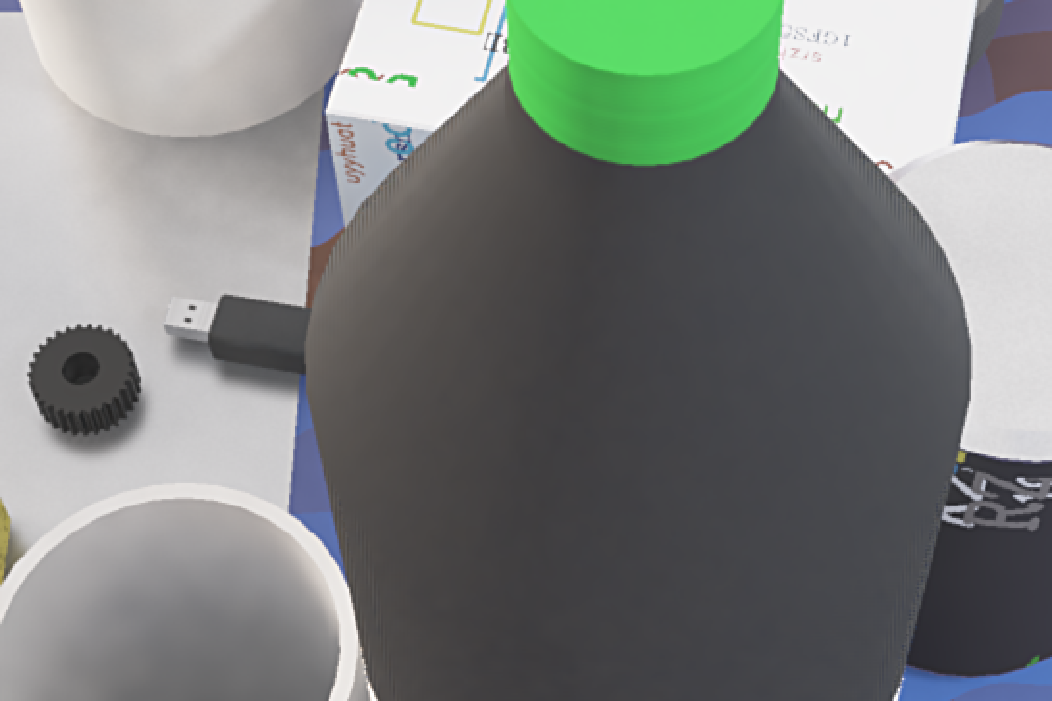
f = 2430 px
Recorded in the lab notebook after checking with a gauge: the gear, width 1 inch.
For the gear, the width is 1 inch.
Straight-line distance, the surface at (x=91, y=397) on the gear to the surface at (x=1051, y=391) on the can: 10 inches.
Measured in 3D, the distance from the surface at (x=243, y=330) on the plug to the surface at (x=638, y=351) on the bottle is 13 inches.
